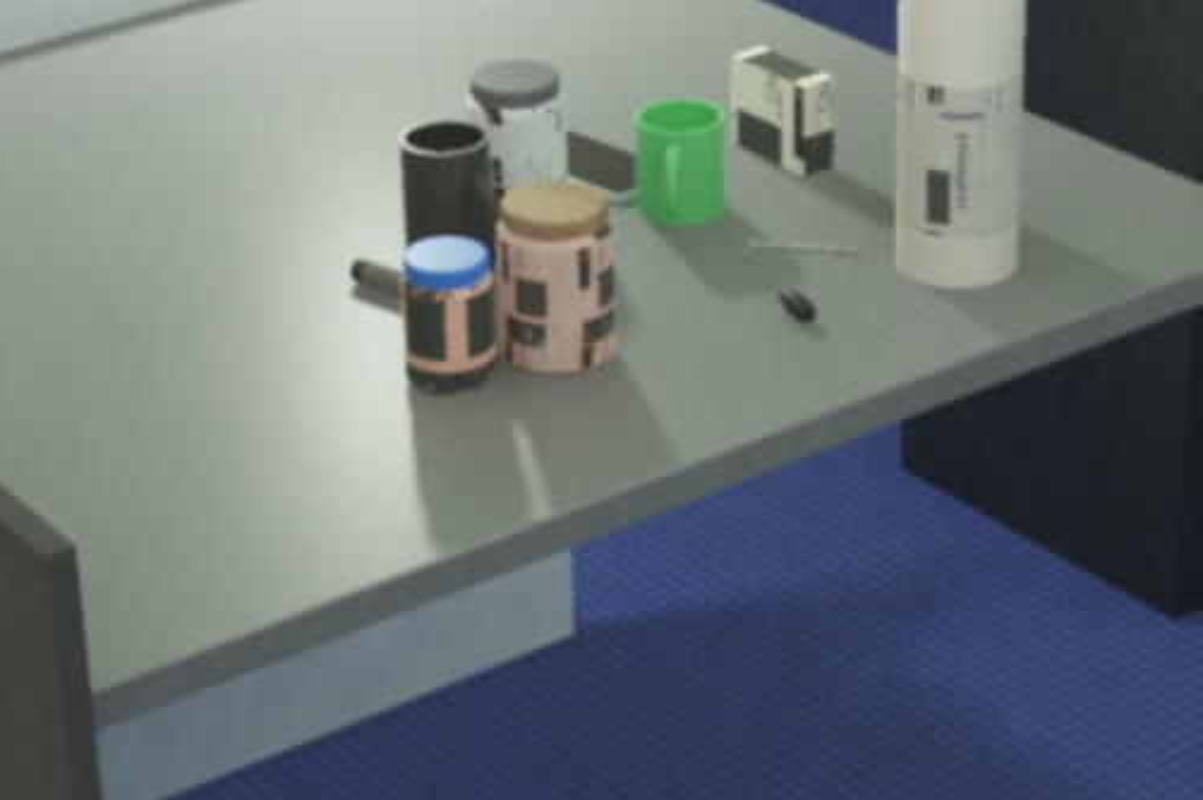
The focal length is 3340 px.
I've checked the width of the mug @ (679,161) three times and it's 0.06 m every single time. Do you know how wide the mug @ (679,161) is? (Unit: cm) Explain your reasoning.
Actual size ≈ 6.0 cm (given)
Answer: 6.0 cm
